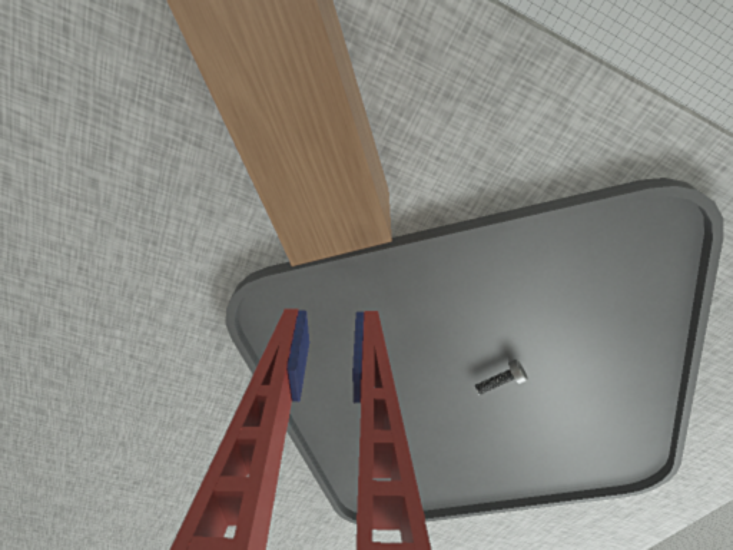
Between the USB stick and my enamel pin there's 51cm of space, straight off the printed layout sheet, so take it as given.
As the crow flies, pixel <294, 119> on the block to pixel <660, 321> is 25.1cm.
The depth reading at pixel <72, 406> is 33.9cm.
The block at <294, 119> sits 16.5cm from the camera.
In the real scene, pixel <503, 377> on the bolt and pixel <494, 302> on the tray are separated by 5.7cm, point to point.
